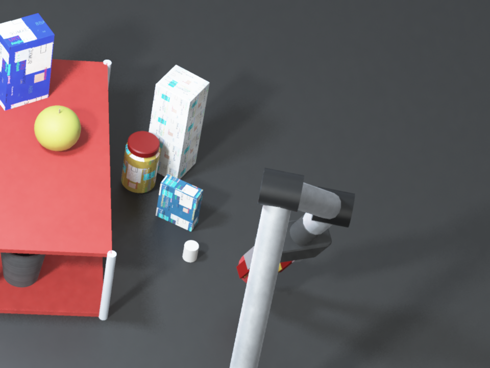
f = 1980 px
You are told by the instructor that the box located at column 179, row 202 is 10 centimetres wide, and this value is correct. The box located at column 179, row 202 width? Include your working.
Physical size ≈ 10.0 cm (as stated)
Answer: 10.0 cm
